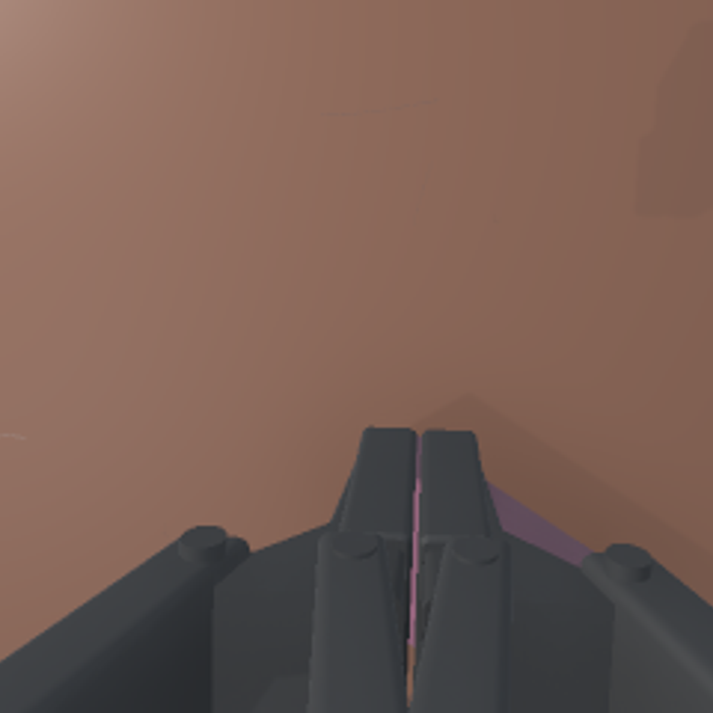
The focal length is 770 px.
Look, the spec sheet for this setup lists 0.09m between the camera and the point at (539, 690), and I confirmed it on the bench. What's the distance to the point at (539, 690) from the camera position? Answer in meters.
0.09
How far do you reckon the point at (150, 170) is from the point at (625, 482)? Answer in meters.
0.19
